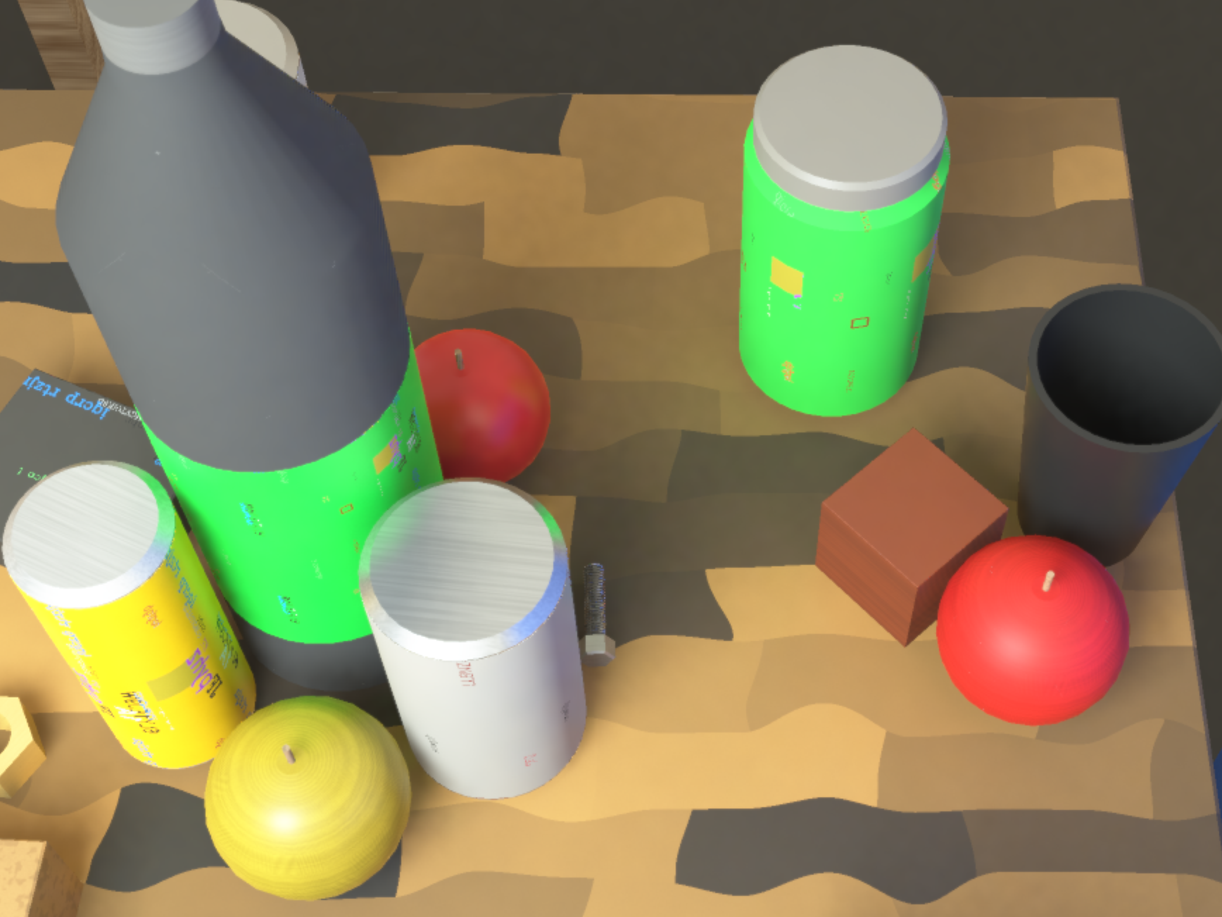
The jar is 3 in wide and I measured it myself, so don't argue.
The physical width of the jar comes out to 3 in.
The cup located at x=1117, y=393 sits 30 in from the camera.
